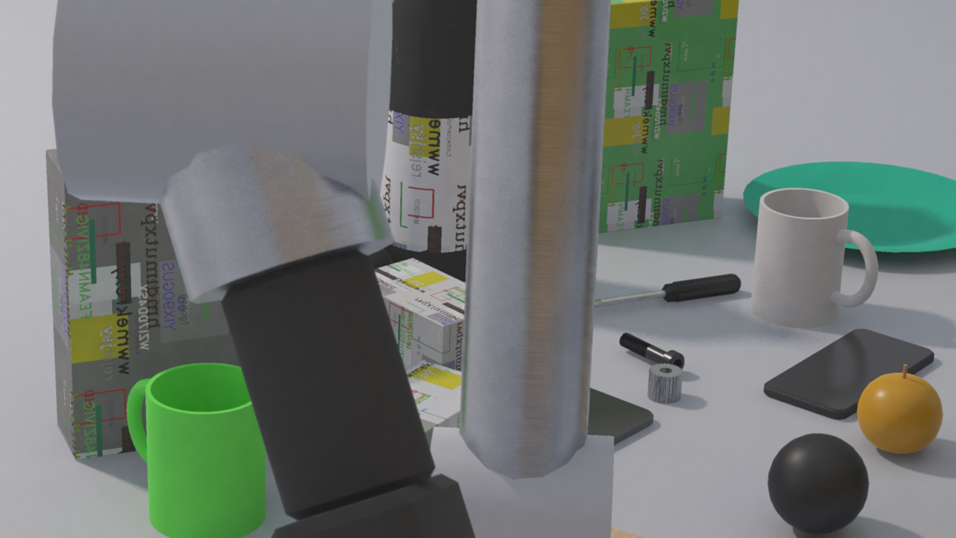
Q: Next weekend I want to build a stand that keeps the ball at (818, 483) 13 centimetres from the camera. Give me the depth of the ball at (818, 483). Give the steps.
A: True span: about 6.5 cm
Opposite edges: (779, 514), (856, 452)
Apparent span = sqrt((856 - 779)^2 + (514 - 452)^2) = 99 px
Focal length: about 2240 px
Depth = focal length * true span / apparent span = 2240 * 6.5 / 99 = 147.1 cm
